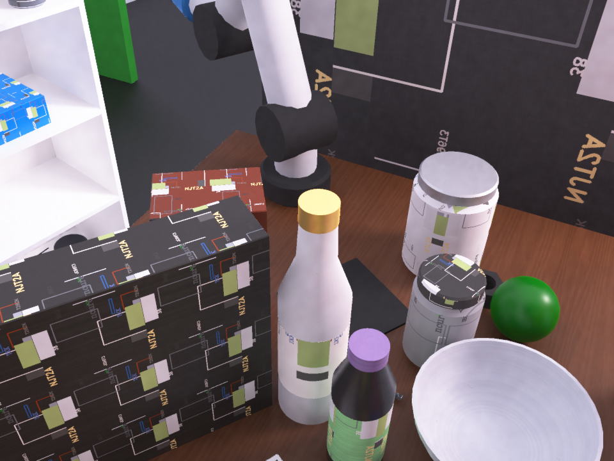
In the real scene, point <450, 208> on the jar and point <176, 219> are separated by 300 millimetres, point to point.
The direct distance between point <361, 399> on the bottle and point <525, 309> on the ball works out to 230 millimetres.
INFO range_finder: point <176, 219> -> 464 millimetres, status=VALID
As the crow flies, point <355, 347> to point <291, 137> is 353 millimetres.
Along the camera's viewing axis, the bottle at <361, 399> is 464 millimetres out.
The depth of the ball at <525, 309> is 610 millimetres.
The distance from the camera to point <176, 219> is 464 millimetres.
